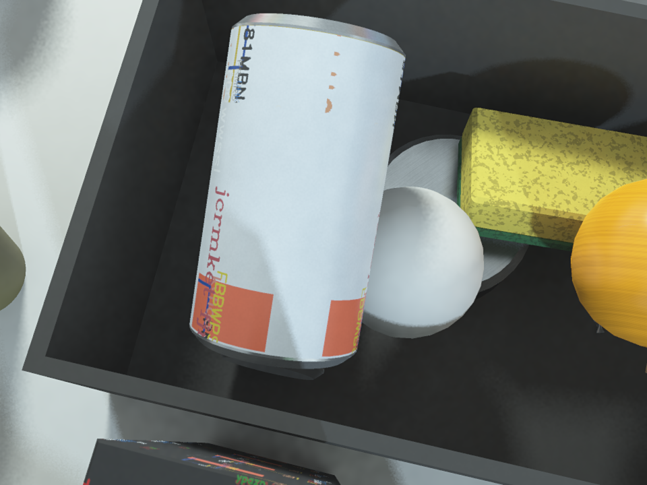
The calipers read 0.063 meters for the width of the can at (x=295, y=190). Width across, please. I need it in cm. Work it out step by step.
Physical size ≈ 6.3 cm (from the question)
Answer: 6.3 cm
